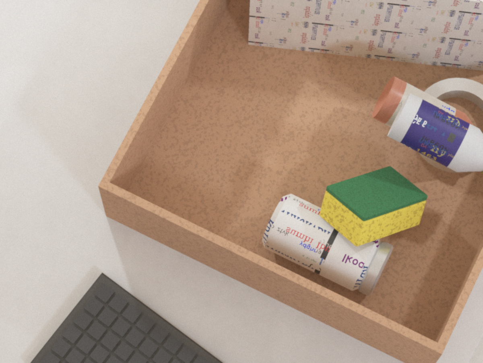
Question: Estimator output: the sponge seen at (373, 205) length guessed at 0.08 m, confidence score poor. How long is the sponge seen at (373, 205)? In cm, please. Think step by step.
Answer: Distance from the camera ≈ 174.7 cm
Edges: (326, 221), (419, 188)
Apparent size = √((419 - 326)² + (221 - 188)²) = 99 px
Focal length ≈ 1610 px
Real size = distance from the camera · apparent size / focal length = 174.7 · 99 / 1610 = 10.7 cm
